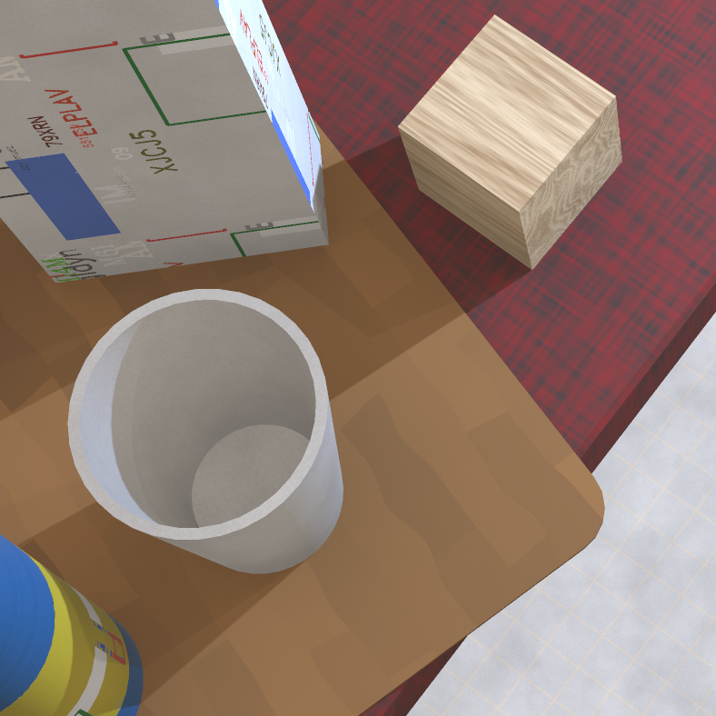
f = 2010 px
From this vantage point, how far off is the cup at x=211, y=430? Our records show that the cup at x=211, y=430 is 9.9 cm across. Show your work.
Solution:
True size ≈ 9.9 cm, as given
Edge pixels: (83, 366), (341, 473)
Size in pixels = √((341 - 83)² + (473 - 366)²) = 279 px
Distance = focal length · true size / size in pixels = 2010 · 9.9 / 279 = 71.3 cm
